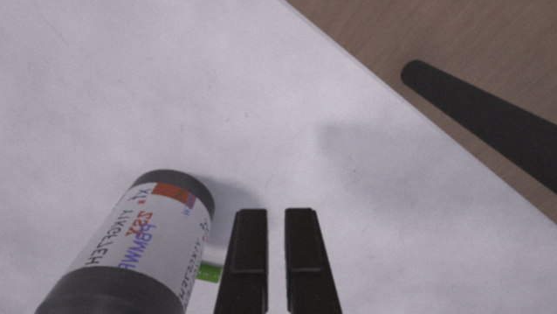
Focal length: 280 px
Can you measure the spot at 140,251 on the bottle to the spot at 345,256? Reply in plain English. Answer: Straight line: 0.152 m.
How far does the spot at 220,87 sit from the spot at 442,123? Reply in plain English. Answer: I get 1.128 m.
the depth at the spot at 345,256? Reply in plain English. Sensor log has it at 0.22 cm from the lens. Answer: 0.22 cm can't be right. It looks like about 0.221 m.
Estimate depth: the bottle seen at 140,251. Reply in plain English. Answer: I'd say 0.126 m.
